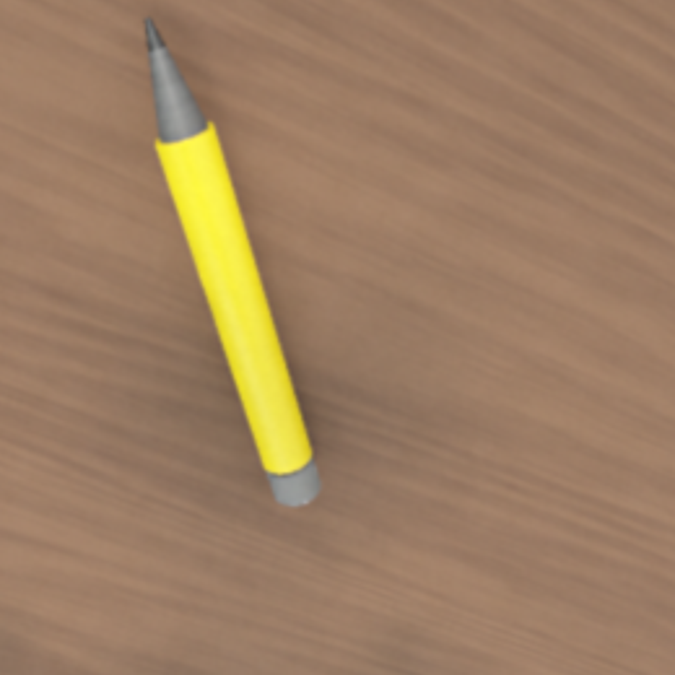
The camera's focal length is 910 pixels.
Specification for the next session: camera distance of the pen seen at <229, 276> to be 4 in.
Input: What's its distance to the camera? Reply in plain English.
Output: Depth: 5.8 in.
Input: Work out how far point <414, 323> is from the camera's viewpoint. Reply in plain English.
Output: The camera is 6.5 in from point <414, 323>.
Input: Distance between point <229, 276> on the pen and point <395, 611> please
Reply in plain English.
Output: Estimated: 3.6 in.
